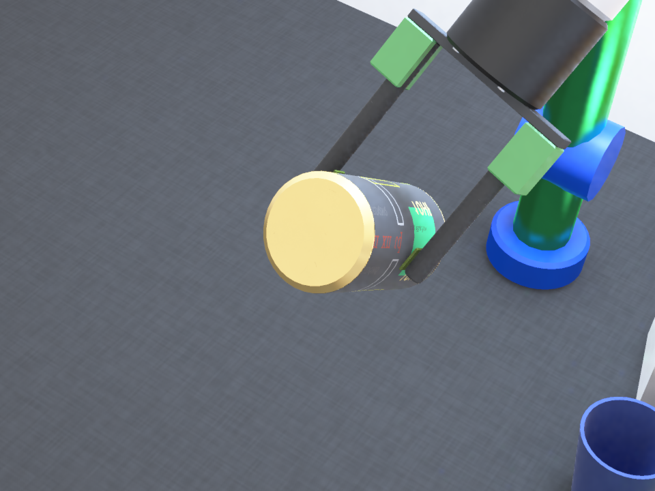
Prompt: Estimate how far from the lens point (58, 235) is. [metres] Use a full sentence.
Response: Seen from the camera, point (58, 235) lies at a depth of 1.158 metres.

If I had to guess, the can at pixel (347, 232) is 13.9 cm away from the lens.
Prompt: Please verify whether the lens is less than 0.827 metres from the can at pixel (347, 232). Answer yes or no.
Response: Yes.

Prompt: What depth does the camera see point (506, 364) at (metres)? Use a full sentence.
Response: The camera is separated from point (506, 364) by 1.099 metres.

